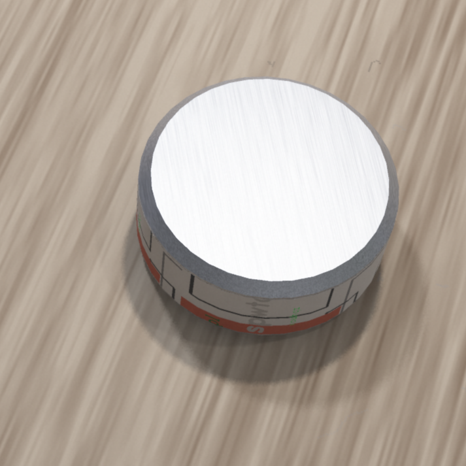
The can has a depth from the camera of 44.2 centimetres.
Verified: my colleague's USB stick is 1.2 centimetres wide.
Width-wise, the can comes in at 8.2 centimetres.
